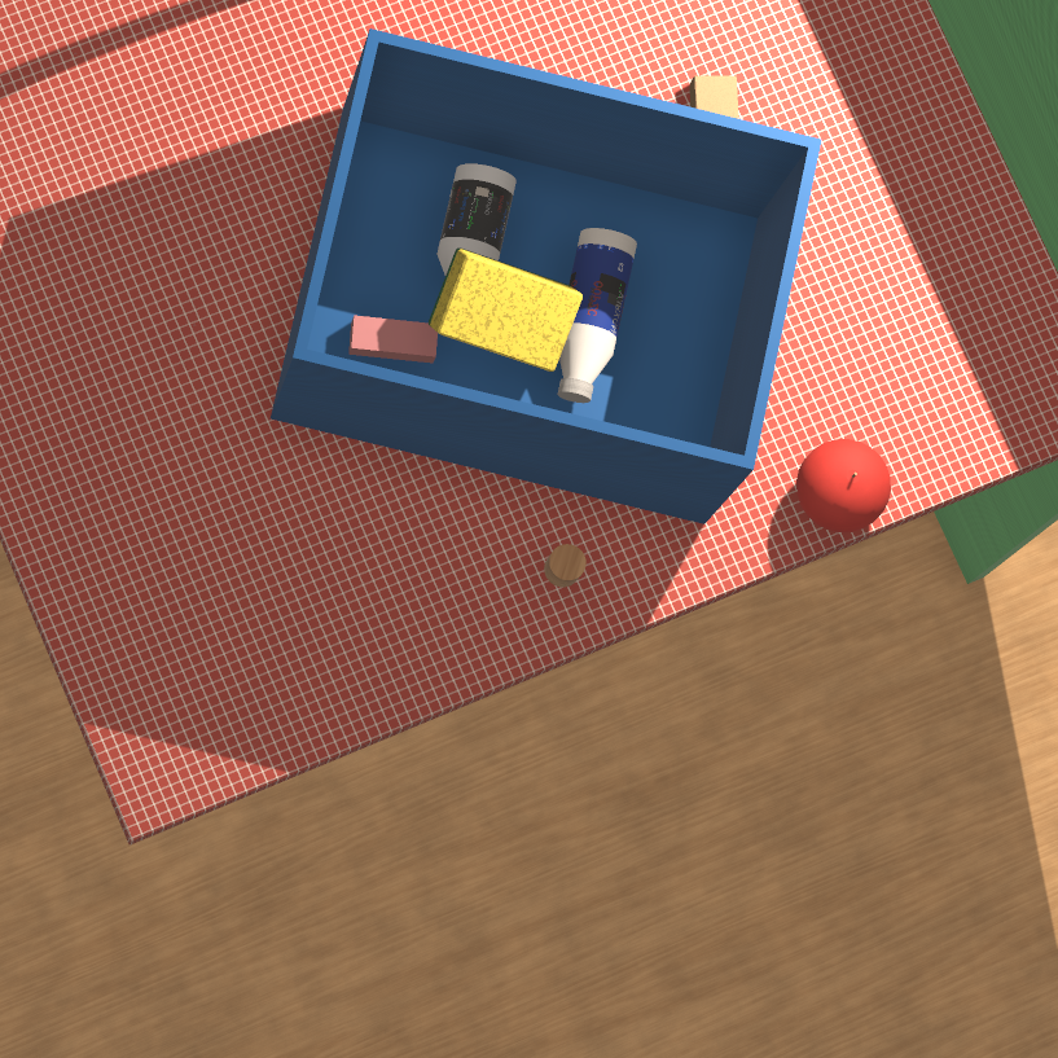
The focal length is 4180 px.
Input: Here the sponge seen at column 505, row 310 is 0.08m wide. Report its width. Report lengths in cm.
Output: 8
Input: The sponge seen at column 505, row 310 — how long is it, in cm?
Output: 13
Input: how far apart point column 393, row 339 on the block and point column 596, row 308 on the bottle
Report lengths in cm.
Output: 19
